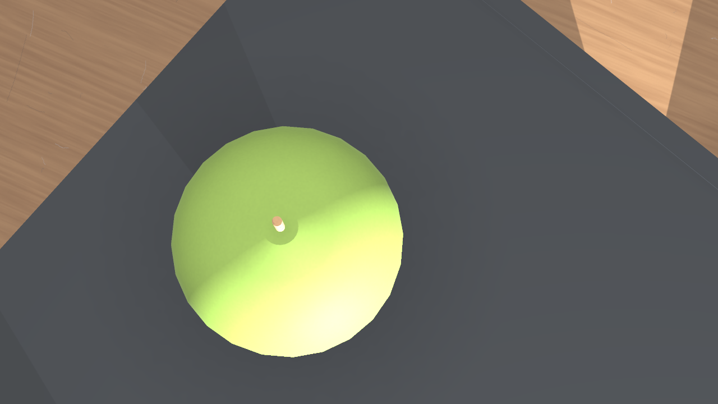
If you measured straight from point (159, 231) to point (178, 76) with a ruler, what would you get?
5 cm.
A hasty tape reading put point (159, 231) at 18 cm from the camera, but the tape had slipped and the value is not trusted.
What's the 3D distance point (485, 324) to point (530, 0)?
52 cm.
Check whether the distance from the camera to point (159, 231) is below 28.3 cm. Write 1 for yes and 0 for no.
0
